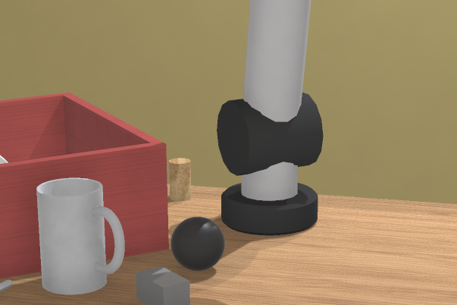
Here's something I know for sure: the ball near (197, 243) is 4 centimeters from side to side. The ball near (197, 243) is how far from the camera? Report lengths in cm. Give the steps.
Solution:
Actual size ≈ 4.0 cm (your figure)
Edge pixels: (179, 225), (216, 262)
Size in the image = sqrt((216 - 179)^2 + (262 - 225)^2) = 52 px
Focal length ≈ 1270 px
Depth = focal length * actual size / size in the image = 1270 * 4.0 / 52 = 97.7 cm
